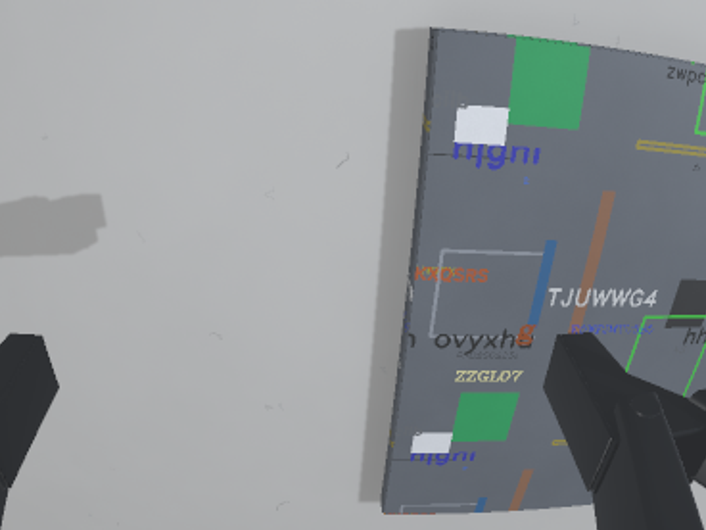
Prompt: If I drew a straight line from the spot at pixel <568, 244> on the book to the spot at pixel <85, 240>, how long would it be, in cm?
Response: 18 centimetres or so.

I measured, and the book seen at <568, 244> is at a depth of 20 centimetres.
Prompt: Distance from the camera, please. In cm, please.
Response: 20 centimetres from the camera.

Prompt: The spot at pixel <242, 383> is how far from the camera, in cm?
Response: Depth: 24 centimetres.

